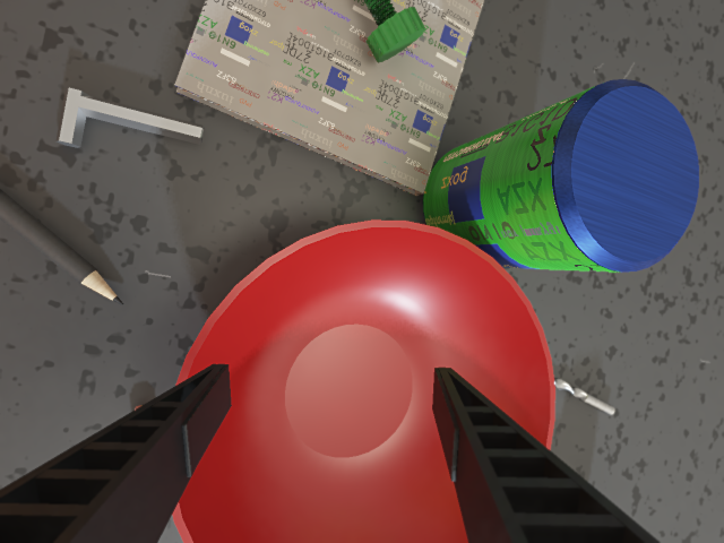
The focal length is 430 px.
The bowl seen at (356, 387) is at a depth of 242 mm.
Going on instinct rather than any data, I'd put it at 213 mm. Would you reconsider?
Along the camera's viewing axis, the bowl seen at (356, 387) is 242 mm out.
